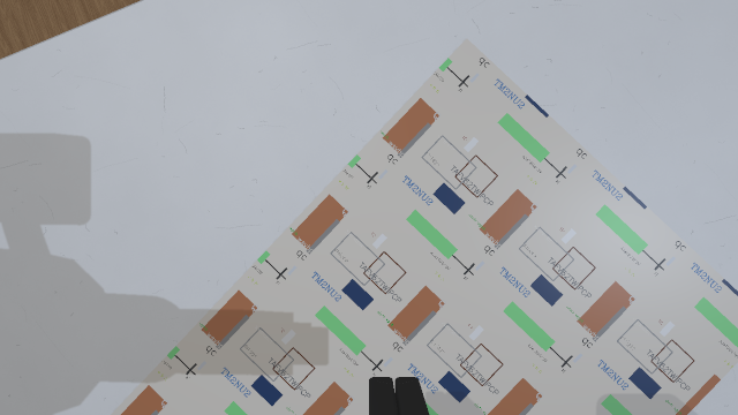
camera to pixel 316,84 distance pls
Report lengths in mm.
224 mm

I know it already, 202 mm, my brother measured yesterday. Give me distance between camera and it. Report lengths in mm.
202 mm

